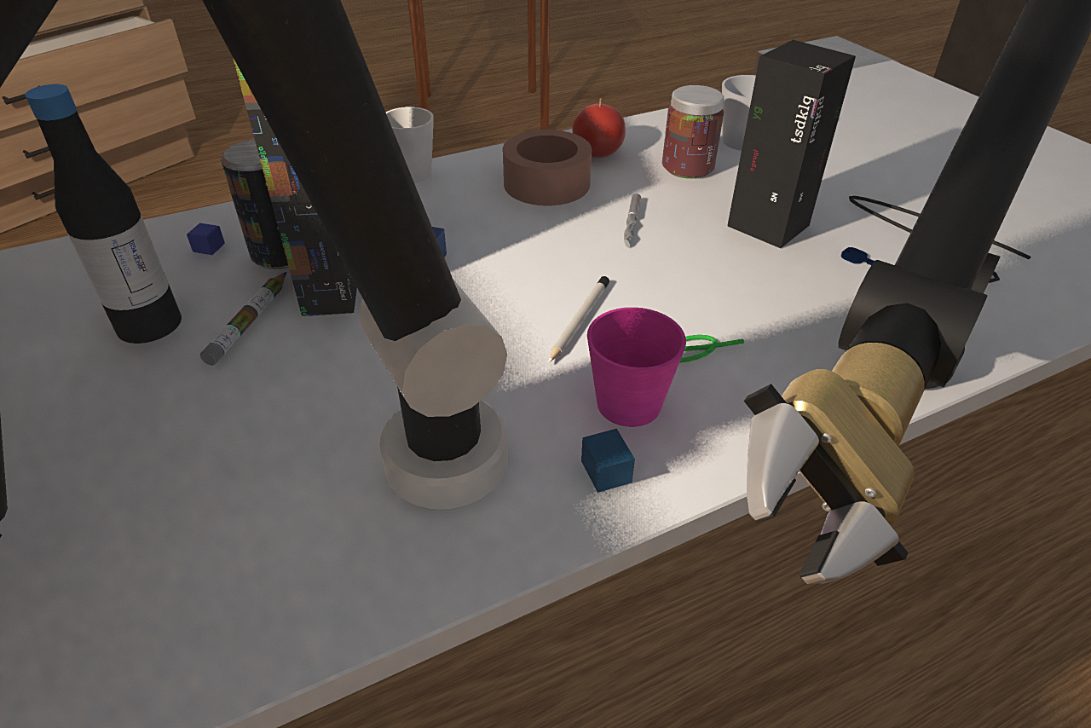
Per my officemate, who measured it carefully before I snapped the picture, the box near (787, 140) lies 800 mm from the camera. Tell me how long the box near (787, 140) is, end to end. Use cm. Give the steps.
Distance from the camera ~ 80.0 cm (as stated)
Edge pixels: (757, 238), (811, 44)
Span in the image = sqrt((811 - 757)**2 + (238 - 44)**2) = 201 px
Focal length ~ 750 px
Real span = distance from the camera * span in the image / focal length = 80.0 * 201 / 750 = 21.4 cm
